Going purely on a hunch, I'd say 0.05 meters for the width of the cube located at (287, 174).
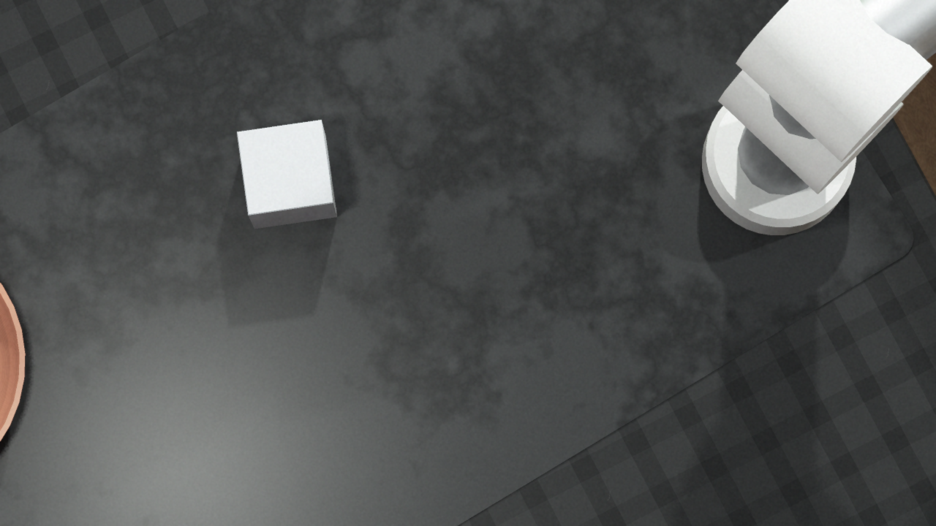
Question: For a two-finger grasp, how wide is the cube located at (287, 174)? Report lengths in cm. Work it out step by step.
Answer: Depth ≈ 149.9 cm
Edges: (244, 180), (330, 168)
Apparent span = √((330 − 244)² + (180 − 168)²) = 87 px
Focal length ≈ 2790 px
Physical span = depth × apparent span ÷ focal length = 149.9 × 87 ÷ 2790 = 4.7 cm
